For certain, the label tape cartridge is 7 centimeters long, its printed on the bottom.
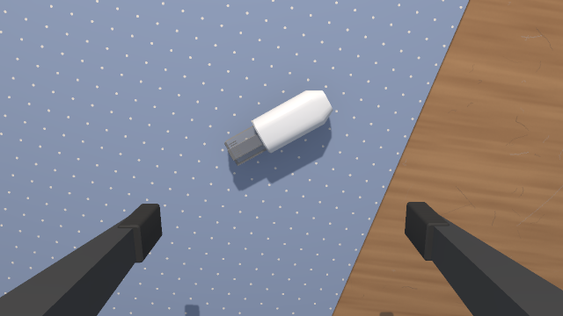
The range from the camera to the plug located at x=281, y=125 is 15 centimeters.
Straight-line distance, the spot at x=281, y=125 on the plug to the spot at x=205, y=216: 6 centimeters.
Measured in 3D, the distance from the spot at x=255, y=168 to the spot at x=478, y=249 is 10 centimeters.
